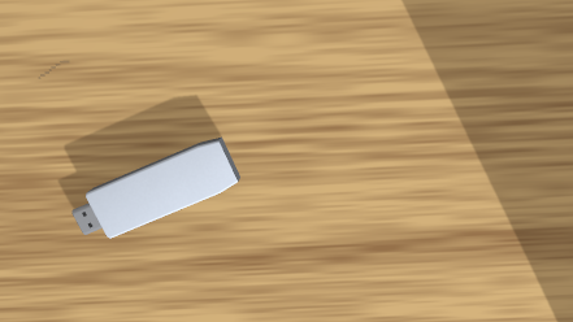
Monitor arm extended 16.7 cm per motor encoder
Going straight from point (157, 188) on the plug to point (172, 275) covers 3 cm.
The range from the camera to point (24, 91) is 16.5 cm.
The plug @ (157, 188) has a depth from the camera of 16.3 cm.
